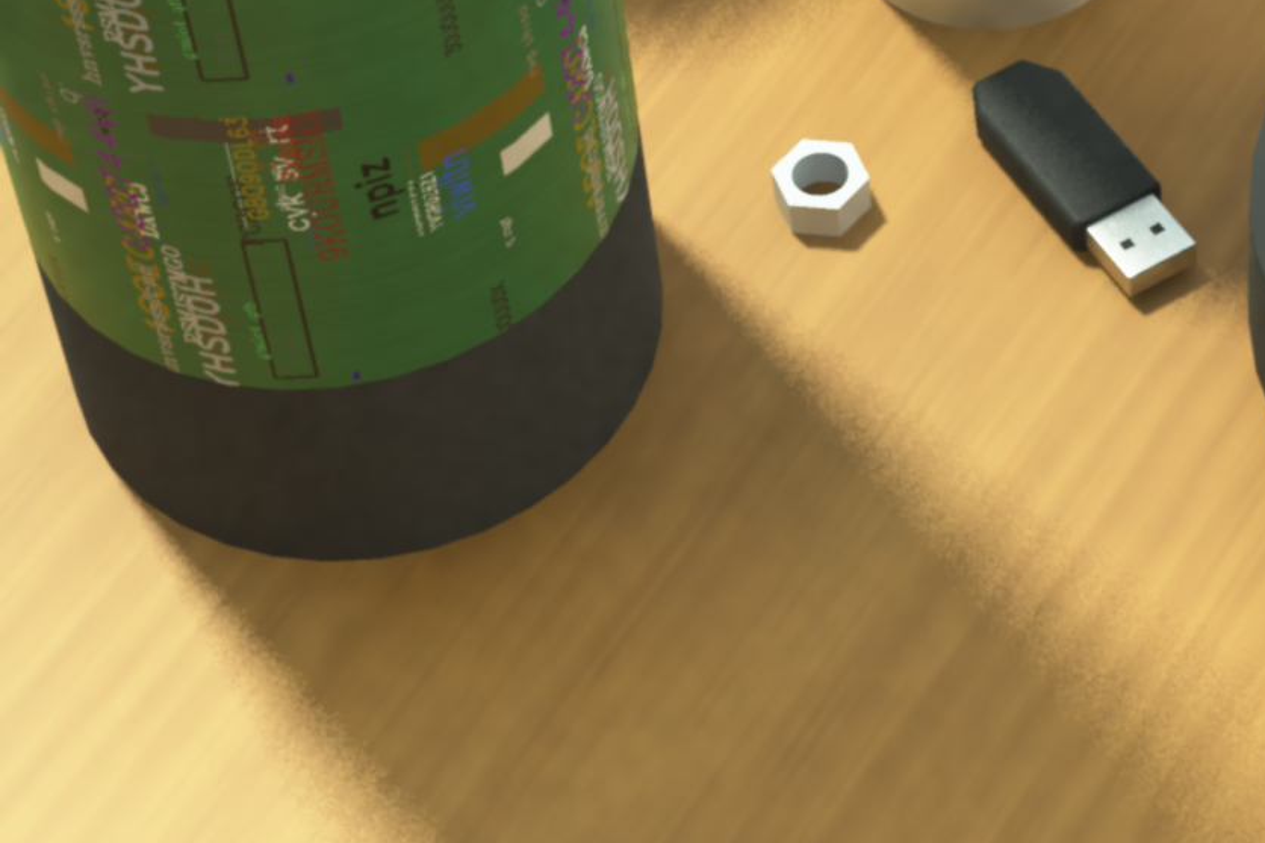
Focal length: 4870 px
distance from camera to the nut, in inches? 28.9
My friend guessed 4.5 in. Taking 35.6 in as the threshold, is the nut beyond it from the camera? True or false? False
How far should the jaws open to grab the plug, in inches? 0.7
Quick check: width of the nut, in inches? 0.6
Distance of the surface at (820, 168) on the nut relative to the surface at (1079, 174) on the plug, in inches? 1.6
